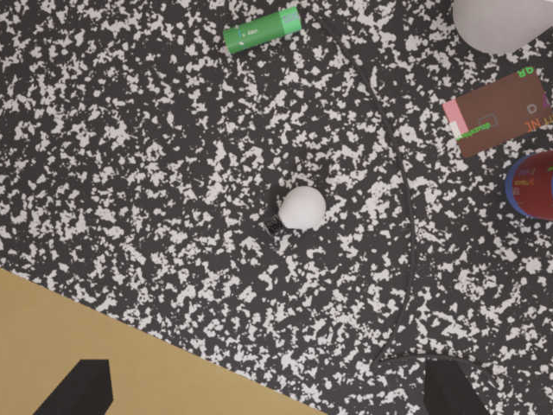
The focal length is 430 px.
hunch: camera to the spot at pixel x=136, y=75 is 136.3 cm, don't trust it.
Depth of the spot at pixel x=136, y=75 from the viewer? About 42.1 cm.
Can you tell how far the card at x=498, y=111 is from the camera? About 38.2 cm.
